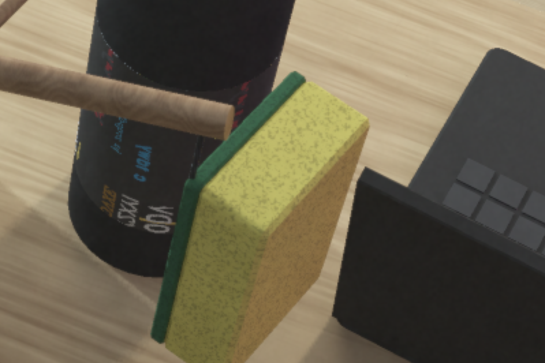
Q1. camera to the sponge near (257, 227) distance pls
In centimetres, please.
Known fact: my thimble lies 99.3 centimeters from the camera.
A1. 72.4 centimetres

